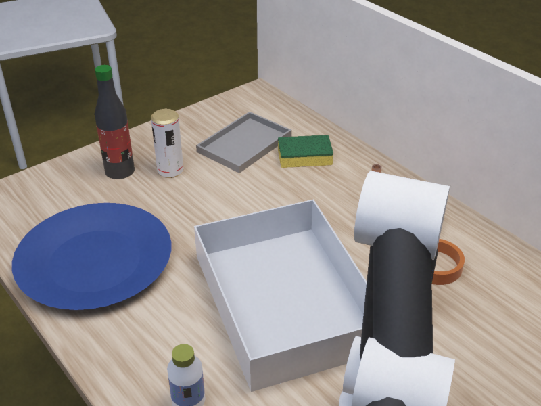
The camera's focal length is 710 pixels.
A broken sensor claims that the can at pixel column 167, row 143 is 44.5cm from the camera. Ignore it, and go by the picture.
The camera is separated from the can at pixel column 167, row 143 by 137.8cm.
